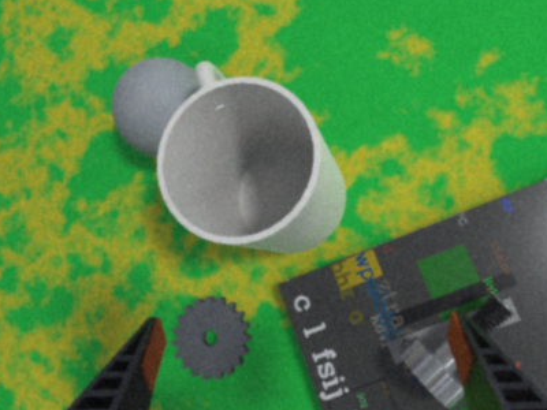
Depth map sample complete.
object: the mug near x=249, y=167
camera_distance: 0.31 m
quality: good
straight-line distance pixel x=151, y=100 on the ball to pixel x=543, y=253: 0.24 m
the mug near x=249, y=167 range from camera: 0.31 m
